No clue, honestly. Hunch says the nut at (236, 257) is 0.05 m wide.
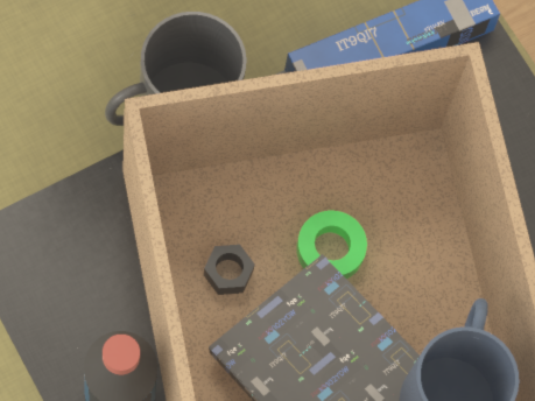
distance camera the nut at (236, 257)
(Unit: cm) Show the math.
Physical size ~ 3.9 cm
Opposite edges: (208, 259), (249, 279)
Size in the image = sqrt((249 - 208)**2 + (279 - 259)**2) = 46 px
Focal length ~ 2190 px
Distance = focal length * physical size / size in the image = 2190 * 3.9 / 46 = 185.7 cm
